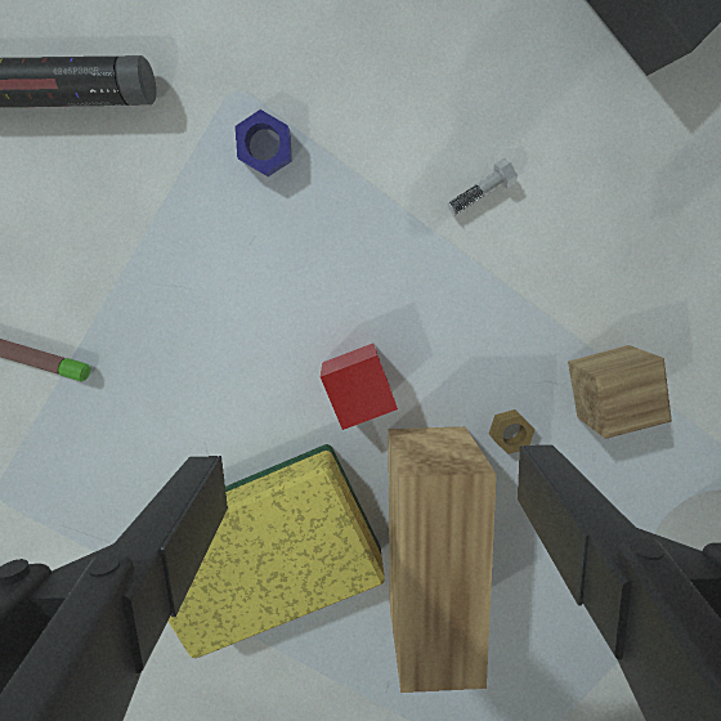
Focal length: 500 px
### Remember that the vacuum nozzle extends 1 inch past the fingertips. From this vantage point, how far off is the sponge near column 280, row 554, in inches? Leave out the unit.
8

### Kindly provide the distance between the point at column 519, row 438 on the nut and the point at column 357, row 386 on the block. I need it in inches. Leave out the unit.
3

